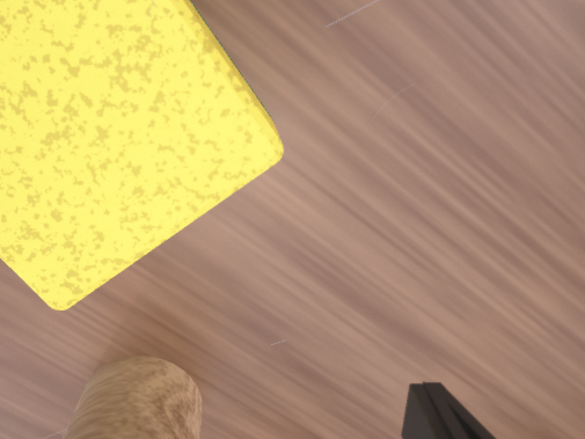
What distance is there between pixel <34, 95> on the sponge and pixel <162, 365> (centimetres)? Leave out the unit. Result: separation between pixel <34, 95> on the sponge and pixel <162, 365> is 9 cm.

9

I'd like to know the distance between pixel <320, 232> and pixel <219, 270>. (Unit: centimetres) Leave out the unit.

3.1

